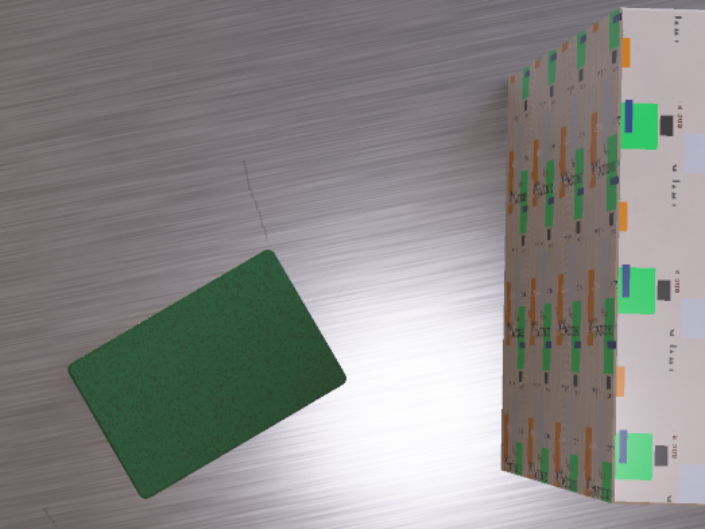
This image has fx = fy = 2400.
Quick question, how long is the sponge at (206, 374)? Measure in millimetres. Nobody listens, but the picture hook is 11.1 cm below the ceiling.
Approximately 95 mm
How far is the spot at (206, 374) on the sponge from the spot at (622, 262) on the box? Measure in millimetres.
Approximately 220 mm
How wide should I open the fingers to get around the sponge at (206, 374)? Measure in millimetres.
Approximately 62 mm
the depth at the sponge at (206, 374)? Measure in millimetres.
Approximately 959 mm
